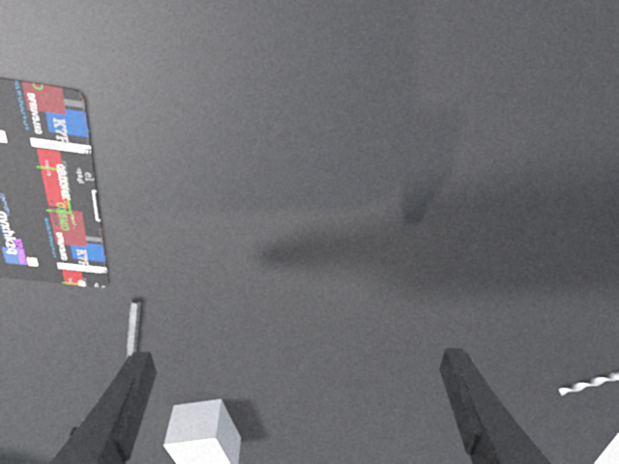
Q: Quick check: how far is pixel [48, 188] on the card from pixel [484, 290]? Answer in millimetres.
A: 183 millimeters
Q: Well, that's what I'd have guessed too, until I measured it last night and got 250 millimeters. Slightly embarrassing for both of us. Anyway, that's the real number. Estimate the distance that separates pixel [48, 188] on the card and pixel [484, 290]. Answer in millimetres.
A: 250 millimeters
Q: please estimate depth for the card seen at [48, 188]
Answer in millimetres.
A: 214 millimeters
